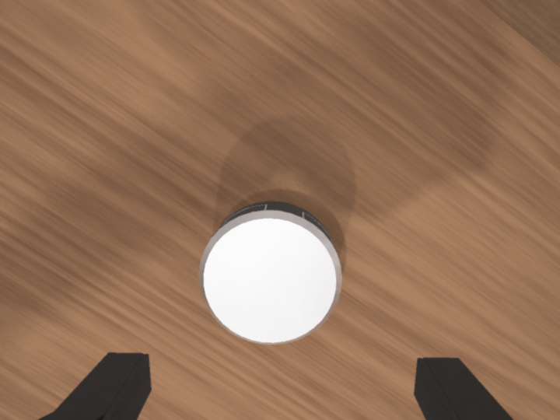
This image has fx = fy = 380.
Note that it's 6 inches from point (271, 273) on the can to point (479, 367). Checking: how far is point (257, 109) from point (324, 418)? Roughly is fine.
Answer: about 8 inches
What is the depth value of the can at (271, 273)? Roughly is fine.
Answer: about 8 inches
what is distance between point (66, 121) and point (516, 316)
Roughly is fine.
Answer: about 11 inches
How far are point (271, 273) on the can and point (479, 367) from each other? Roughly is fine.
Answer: 6 inches
